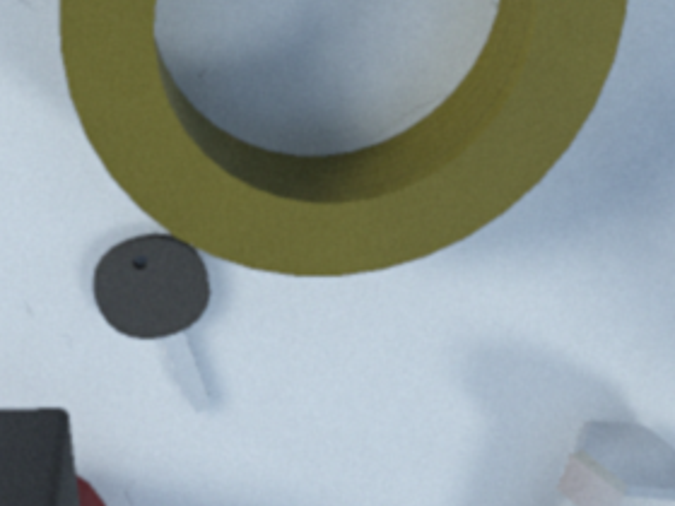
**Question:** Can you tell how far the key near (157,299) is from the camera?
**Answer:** 297 mm.

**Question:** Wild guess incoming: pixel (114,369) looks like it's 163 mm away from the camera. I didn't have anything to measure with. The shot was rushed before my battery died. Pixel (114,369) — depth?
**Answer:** 308 mm.

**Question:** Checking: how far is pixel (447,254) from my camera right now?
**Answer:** 308 mm.

